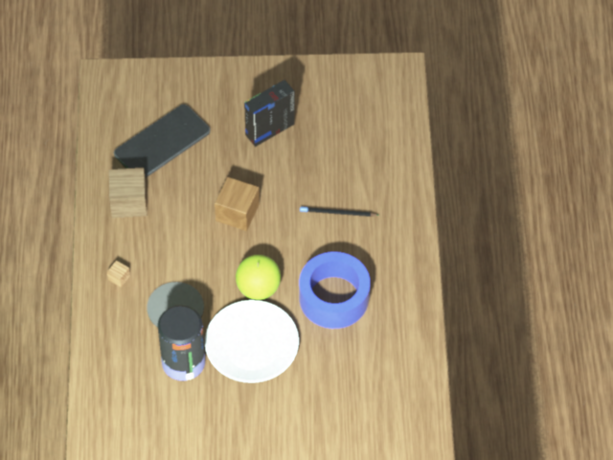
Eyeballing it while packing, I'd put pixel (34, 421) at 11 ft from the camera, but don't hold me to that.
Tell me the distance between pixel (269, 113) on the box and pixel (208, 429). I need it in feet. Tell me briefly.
roughly 1.8 ft
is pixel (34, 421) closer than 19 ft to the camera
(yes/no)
yes
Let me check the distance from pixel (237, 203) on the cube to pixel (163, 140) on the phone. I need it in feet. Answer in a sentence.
I get 0.7 ft.
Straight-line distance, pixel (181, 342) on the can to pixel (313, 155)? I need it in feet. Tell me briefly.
1.5 ft or so.
